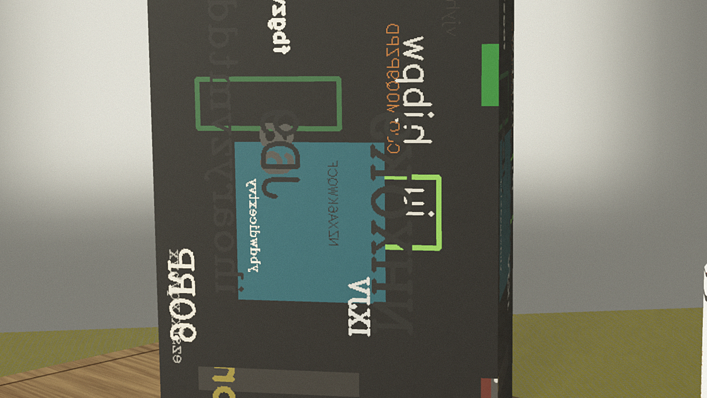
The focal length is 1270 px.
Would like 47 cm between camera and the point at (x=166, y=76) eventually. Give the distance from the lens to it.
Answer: 37.9 cm
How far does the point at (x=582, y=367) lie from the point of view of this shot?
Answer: 435.7 cm
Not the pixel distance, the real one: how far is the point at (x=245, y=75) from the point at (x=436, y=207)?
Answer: 6.8 cm
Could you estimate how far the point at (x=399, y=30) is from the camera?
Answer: 36.4 cm
